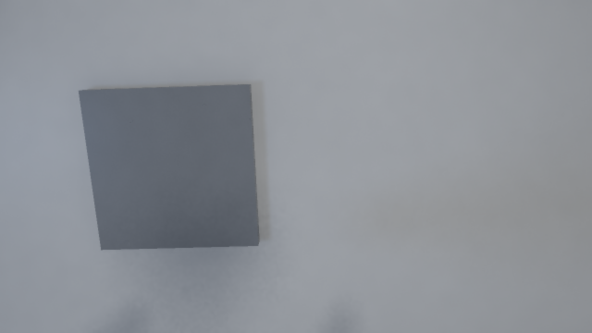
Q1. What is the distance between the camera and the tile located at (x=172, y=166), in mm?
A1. 214 mm from the camera.

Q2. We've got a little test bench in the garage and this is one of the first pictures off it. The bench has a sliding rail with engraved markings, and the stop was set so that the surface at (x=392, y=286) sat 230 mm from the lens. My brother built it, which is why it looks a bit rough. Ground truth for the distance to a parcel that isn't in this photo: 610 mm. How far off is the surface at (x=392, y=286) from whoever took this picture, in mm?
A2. It's 230 mm.

